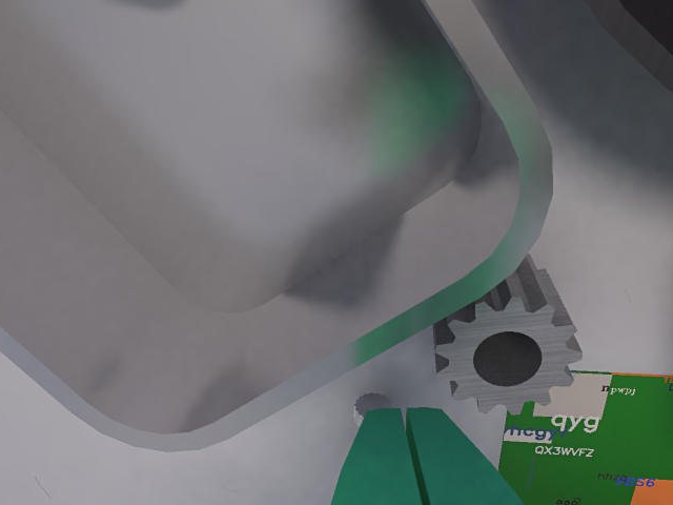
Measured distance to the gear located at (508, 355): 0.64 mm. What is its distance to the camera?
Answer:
0.64 mm can't be right. It looks like about 111 mm.
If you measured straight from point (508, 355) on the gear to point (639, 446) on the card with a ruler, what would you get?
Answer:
approximately 52 mm
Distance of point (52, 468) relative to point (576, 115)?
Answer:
approximately 164 mm
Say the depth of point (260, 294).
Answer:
approximately 122 mm
